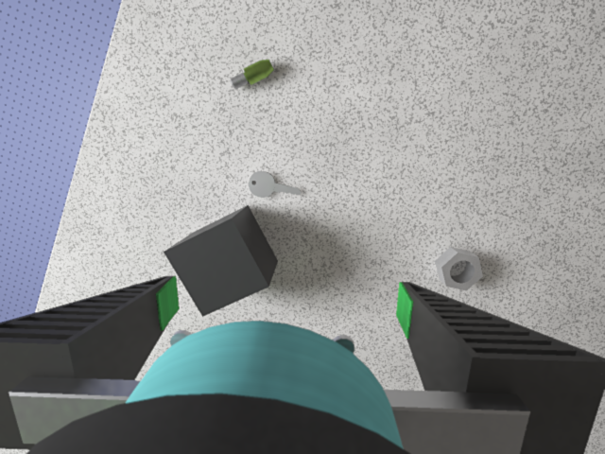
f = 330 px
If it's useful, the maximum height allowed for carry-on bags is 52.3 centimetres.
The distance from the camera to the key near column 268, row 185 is 28.6 centimetres.
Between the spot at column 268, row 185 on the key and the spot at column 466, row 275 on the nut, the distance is 19.4 centimetres.
